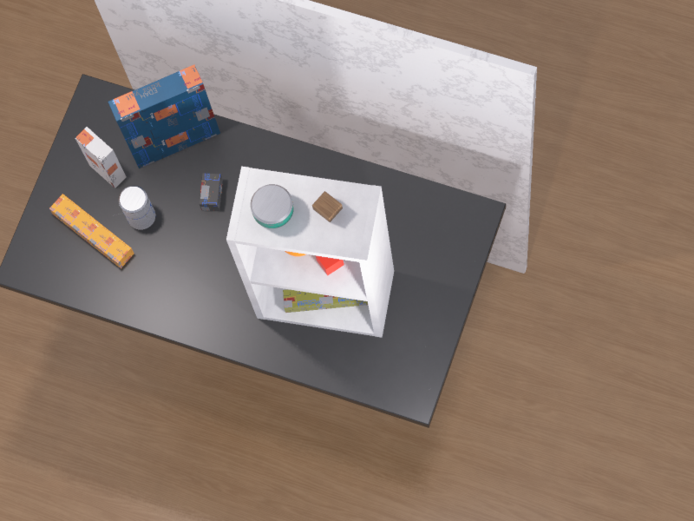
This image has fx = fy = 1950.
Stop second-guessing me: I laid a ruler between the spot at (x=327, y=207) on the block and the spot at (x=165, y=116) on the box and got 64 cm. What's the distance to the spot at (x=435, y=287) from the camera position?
440 cm.

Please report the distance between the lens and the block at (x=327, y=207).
388 cm from the camera.

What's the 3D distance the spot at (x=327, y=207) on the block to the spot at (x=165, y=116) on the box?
It's 64 cm.

